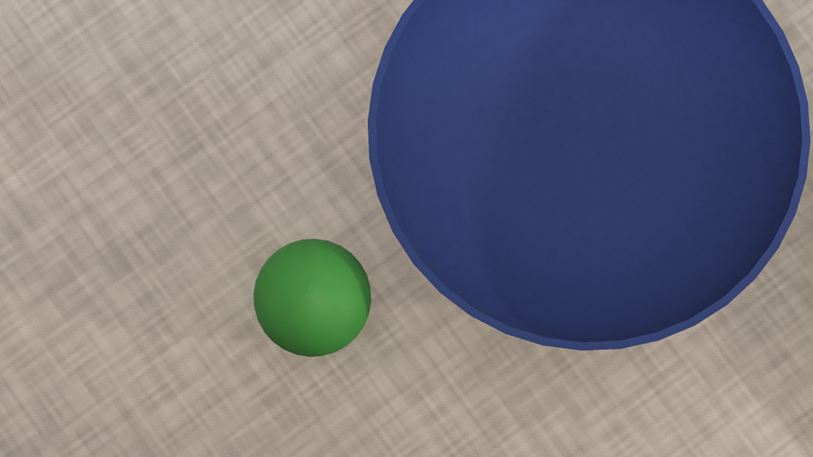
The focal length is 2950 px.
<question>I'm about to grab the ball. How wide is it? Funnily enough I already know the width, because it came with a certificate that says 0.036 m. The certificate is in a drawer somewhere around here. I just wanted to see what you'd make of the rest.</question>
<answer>0.036 m</answer>
